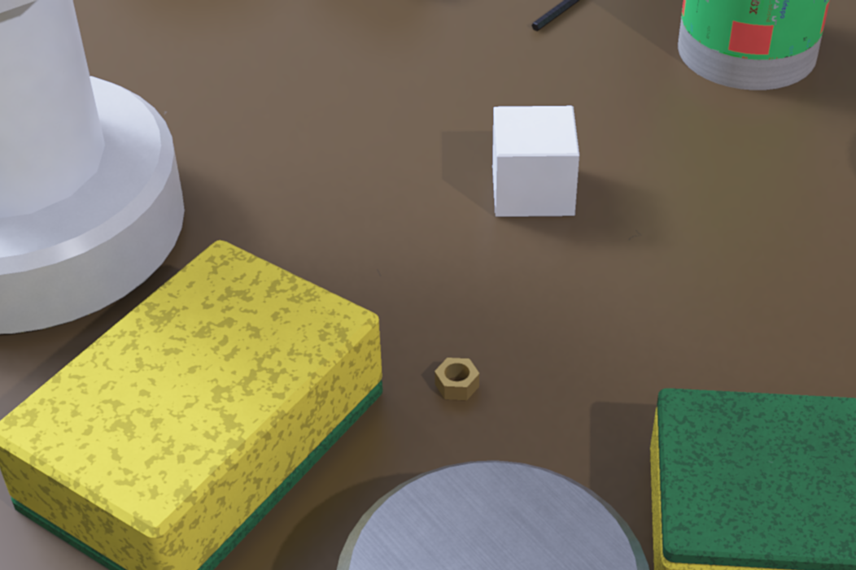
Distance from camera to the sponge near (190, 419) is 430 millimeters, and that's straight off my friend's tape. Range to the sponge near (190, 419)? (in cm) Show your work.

Distance = 43.0 cm (given)
Answer: 43.0 cm
